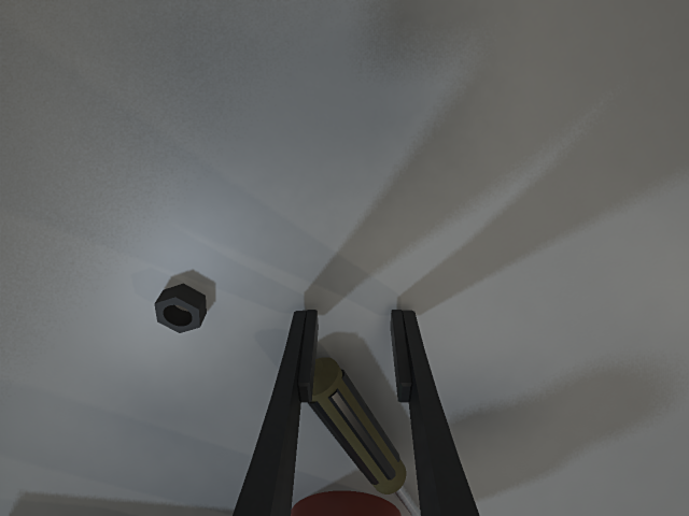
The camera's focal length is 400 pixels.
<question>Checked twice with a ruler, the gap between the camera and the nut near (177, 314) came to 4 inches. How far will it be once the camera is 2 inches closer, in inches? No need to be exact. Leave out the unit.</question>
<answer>2</answer>
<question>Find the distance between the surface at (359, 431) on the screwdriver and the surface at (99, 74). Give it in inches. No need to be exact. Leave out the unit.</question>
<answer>4</answer>
